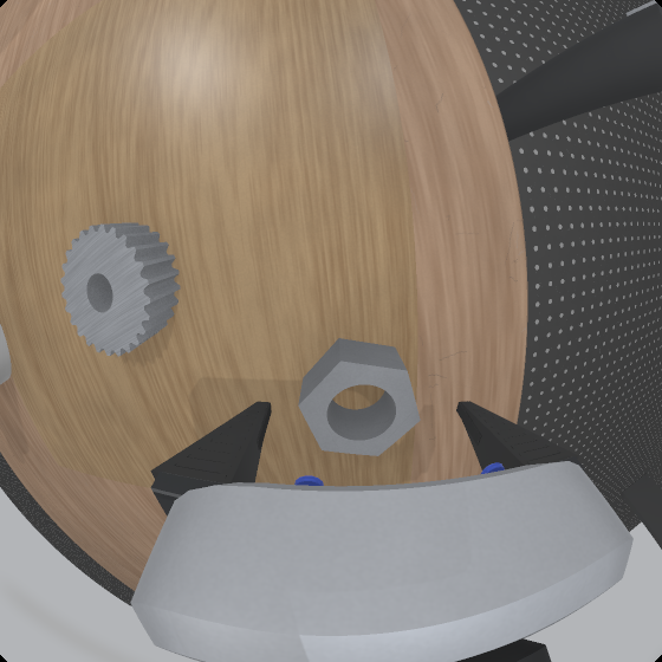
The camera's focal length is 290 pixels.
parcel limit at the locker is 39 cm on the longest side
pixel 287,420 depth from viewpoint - 12.2 cm
